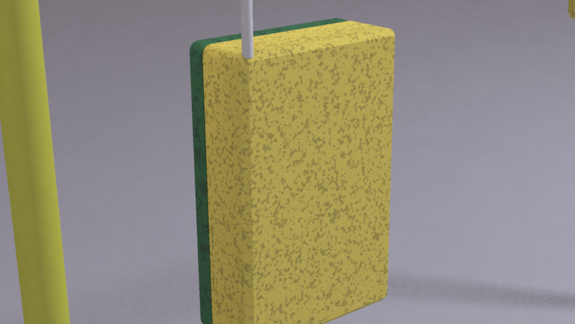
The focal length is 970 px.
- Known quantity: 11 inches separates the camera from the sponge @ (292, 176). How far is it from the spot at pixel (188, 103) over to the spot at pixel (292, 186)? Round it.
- 32 inches
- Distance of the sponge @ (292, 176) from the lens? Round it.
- 11 inches
